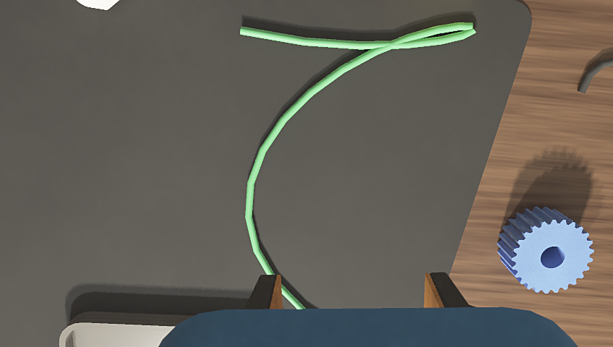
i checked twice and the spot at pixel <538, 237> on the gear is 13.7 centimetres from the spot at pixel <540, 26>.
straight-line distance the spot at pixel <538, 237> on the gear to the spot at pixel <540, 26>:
13.7 centimetres
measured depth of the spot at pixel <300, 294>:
34.5 centimetres
